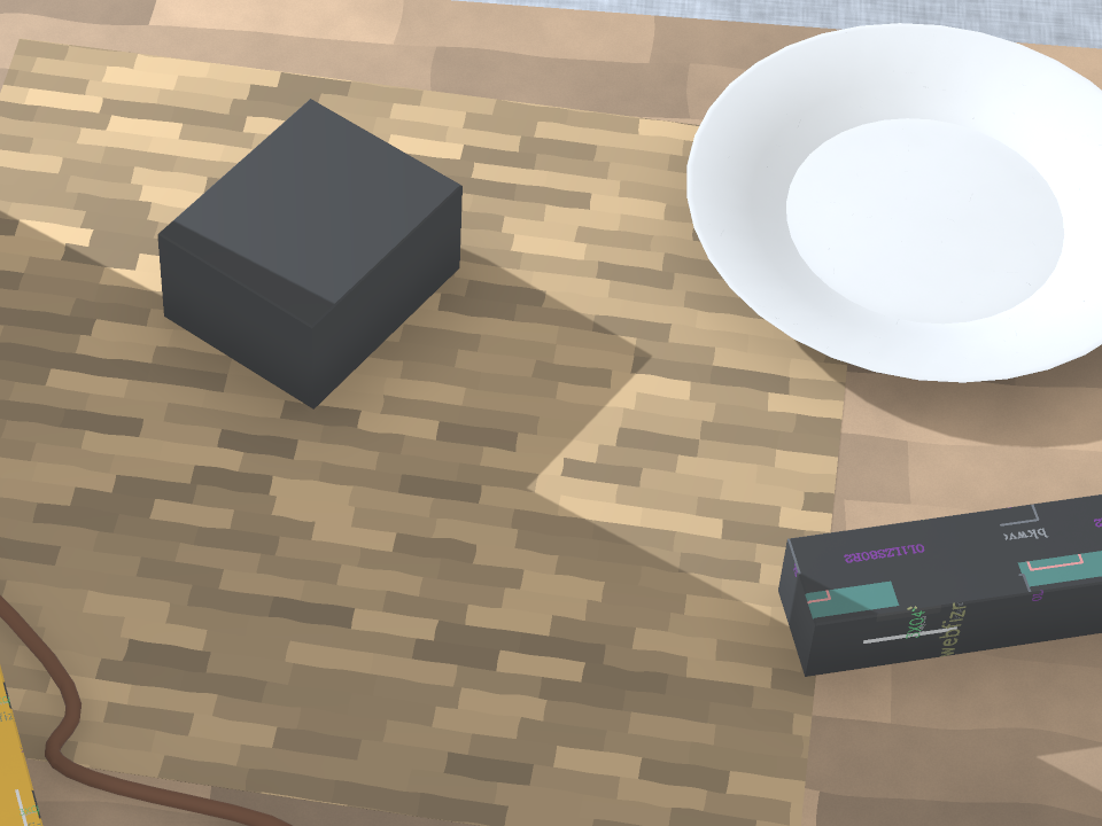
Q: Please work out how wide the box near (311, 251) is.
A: 0.13 meters
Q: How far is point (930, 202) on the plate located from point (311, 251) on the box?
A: 0.31 meters
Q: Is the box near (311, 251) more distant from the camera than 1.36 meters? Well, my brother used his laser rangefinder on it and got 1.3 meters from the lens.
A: no
